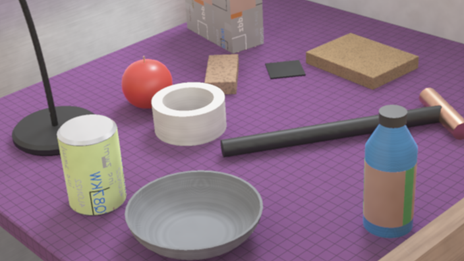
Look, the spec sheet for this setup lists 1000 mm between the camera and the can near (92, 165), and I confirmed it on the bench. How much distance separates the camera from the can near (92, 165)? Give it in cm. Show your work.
Distance ≈ 100.0 cm (from the question)
Answer: 100.0 cm
